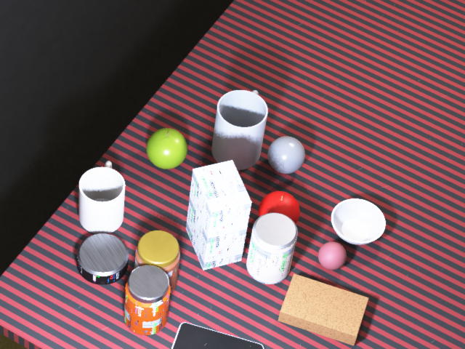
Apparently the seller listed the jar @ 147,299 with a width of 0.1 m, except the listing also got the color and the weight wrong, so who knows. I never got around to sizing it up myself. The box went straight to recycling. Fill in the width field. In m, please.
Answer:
0.07 m
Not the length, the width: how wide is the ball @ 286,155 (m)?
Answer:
0.06 m
